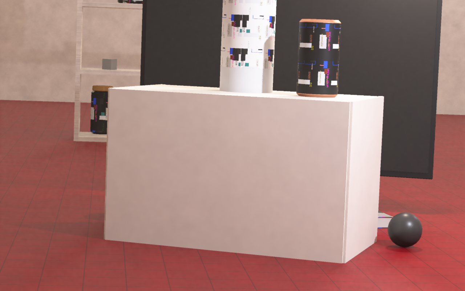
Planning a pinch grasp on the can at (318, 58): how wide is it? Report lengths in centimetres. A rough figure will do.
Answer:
6
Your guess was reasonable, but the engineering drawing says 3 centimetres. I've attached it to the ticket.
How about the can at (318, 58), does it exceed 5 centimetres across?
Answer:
No
